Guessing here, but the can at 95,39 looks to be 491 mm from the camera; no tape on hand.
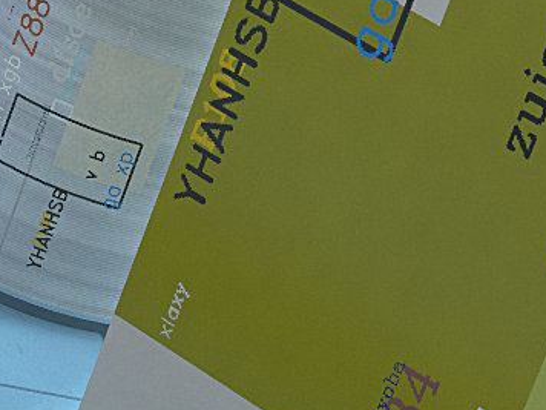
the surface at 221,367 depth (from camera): 674 mm.
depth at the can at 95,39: 770 mm.
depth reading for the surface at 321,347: 660 mm.
